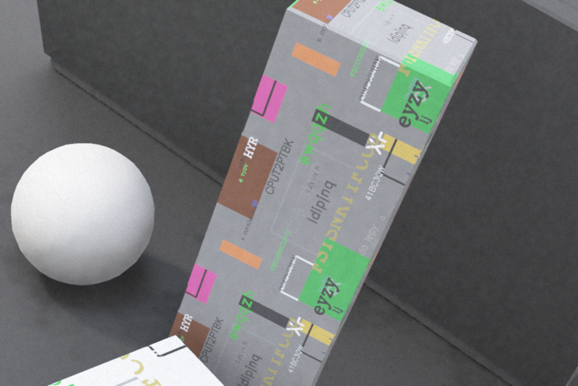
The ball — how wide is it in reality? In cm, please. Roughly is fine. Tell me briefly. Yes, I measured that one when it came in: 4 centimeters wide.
4 centimeters
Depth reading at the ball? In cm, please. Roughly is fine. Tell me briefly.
That's 30 centimeters.
